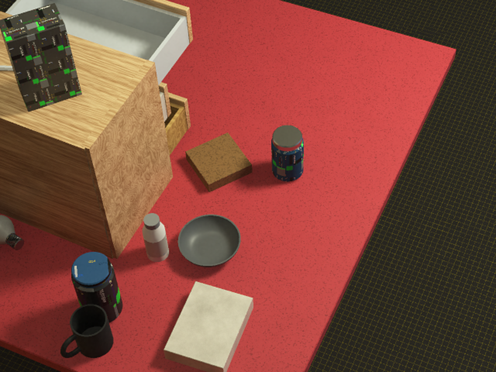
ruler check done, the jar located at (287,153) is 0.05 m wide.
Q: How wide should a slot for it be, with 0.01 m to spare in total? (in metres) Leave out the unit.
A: 0.06
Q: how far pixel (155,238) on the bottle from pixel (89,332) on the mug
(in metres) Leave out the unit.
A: 0.17
